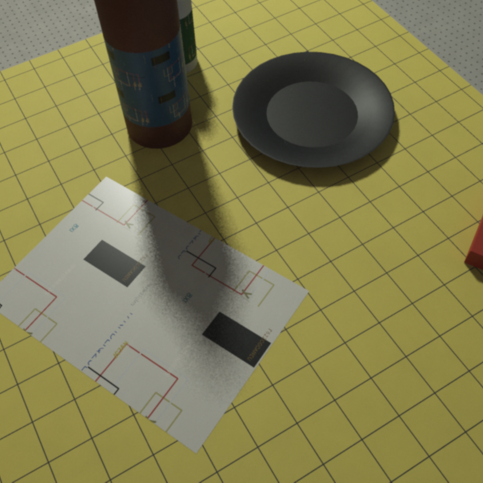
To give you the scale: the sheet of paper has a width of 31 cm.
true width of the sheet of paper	31 cm
